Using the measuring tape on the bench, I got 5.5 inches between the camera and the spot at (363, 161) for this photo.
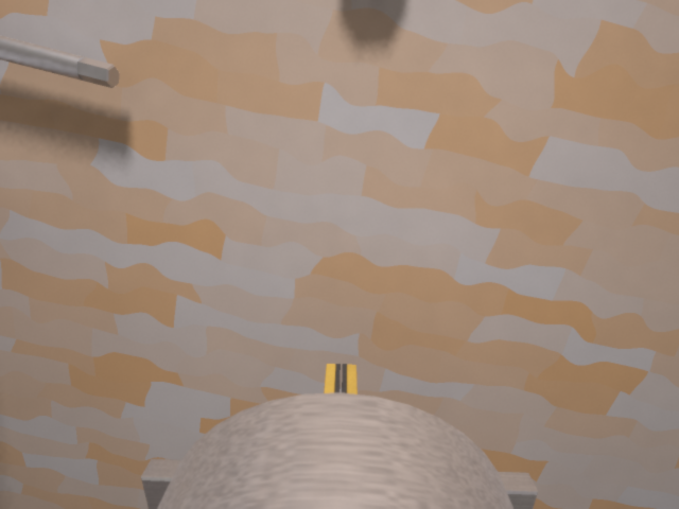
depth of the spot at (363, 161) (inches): 5.5
